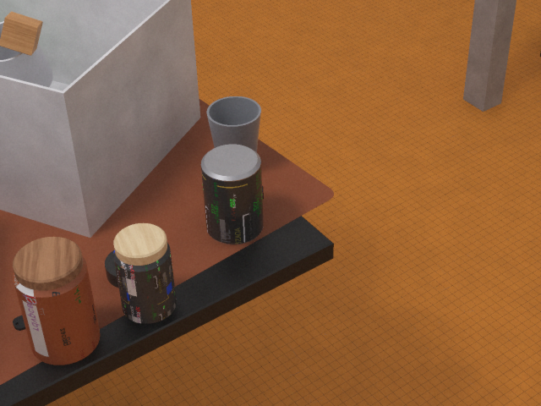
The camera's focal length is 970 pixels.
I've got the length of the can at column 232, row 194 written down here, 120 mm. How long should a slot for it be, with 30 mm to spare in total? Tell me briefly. Going by the figure you gave, it's 150 mm.
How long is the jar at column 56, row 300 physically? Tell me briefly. 138 mm.
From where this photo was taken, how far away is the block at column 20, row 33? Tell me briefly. It's 1239 mm away.
